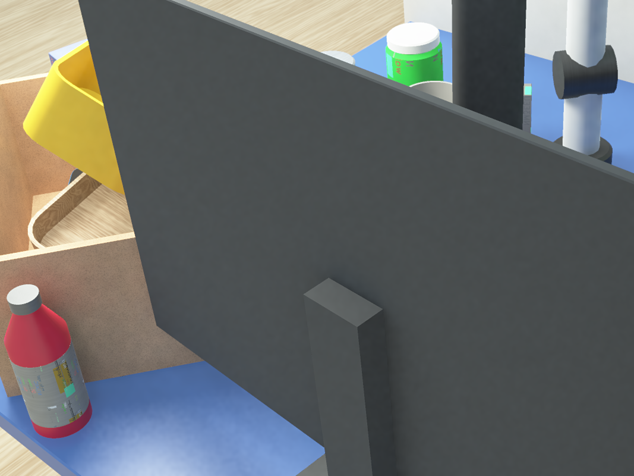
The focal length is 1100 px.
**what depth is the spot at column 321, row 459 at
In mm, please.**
In camera coordinates, the spot at column 321, row 459 has a depth of 1018 mm.

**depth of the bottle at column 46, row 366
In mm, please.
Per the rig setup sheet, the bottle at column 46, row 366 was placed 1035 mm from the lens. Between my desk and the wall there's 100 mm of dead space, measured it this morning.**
Measured from the camera, the bottle at column 46, row 366 is 1035 mm away.

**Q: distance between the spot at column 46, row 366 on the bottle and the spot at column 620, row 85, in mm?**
The direct distance between the spot at column 46, row 366 on the bottle and the spot at column 620, row 85 works out to 915 mm.

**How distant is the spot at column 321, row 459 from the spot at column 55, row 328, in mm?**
As the crow flies, the spot at column 55, row 328 to the spot at column 321, row 459 is 280 mm.

